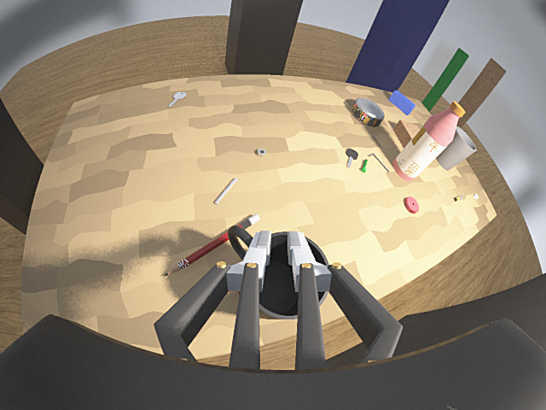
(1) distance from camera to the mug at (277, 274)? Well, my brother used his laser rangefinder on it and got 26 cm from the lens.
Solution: You said it's 26 cm.
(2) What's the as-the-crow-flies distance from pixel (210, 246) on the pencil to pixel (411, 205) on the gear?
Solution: I get 36.4 cm.
